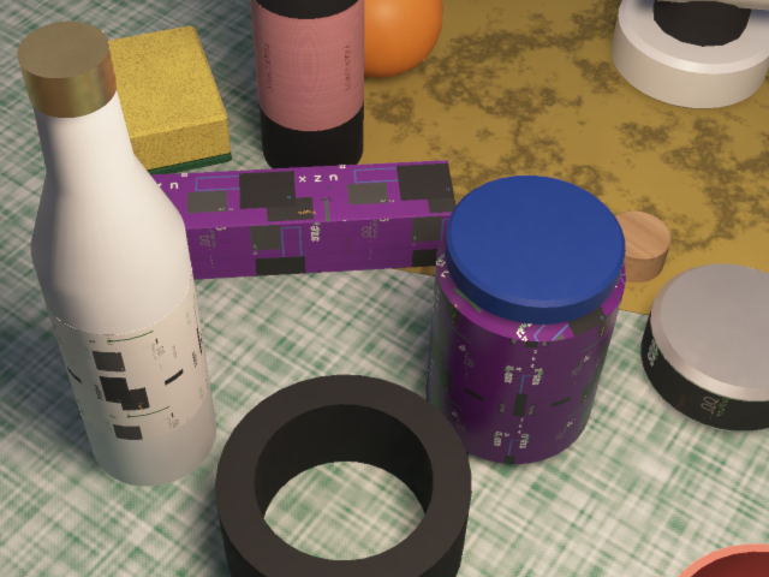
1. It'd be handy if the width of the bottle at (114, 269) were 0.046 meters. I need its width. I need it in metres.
0.058 meters
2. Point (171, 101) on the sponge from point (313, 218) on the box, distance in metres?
0.128 meters
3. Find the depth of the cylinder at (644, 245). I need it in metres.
0.621 meters
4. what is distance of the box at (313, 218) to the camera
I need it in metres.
0.602 meters
